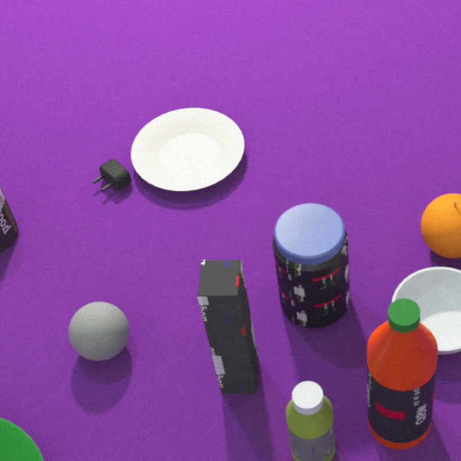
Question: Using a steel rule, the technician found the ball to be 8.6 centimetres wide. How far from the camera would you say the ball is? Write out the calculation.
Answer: Physical size = 8.6 cm (your figure)
Endpoints: (77, 352), (119, 310)
Apparent size = sqrt((119 - 77)^2 + (352 - 310)^2) = 59 px
Focal length ≈ 1000 px
Distance = focal length * physical size / apparent size = 1000 * 8.6 / 59 = 145.8 cm
